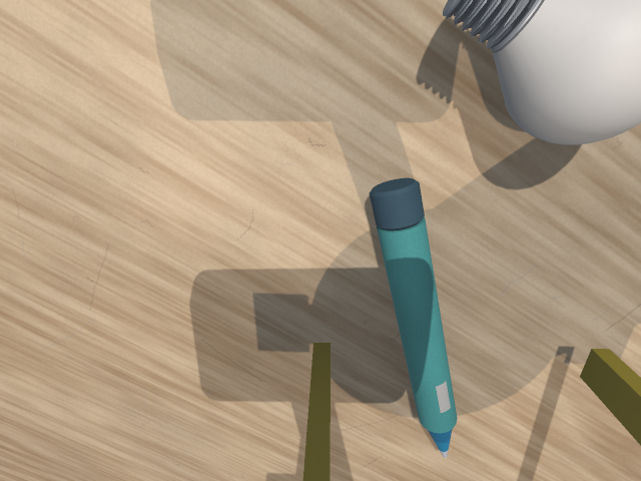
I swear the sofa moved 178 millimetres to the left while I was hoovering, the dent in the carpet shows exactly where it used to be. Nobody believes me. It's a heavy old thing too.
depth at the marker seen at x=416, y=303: 96 millimetres
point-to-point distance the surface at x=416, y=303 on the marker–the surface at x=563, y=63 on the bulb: 65 millimetres
